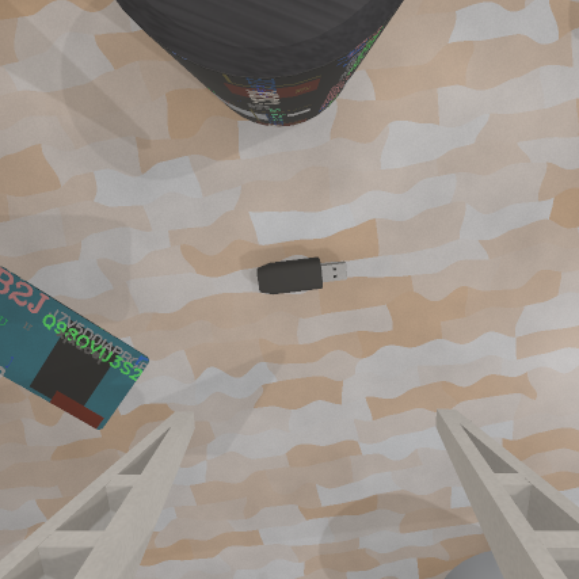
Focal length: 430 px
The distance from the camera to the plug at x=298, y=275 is 20.3 cm.
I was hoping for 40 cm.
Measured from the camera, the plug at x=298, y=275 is 20.3 cm away.
